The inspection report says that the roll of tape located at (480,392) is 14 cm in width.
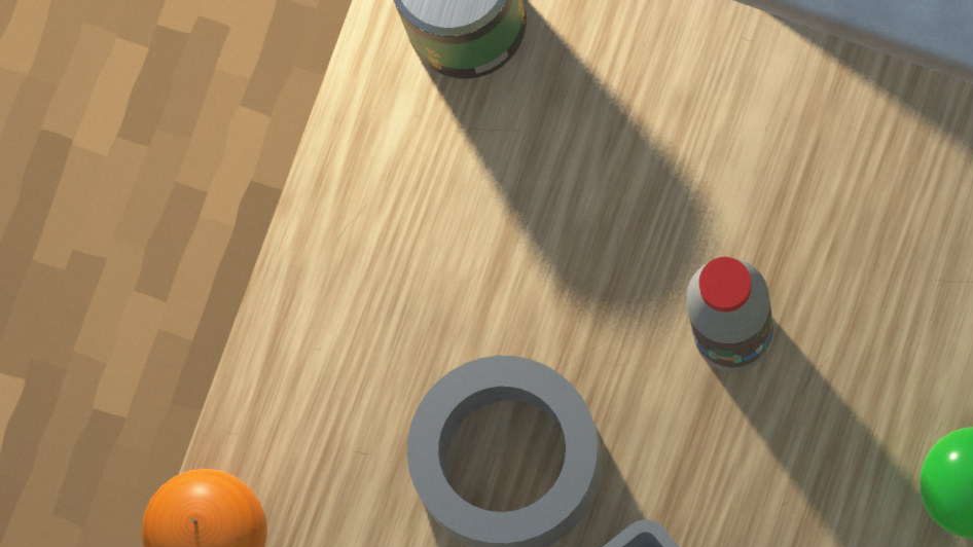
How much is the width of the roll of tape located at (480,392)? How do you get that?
Actual size = 14.0 cm (from the question)
Answer: 14.0 cm
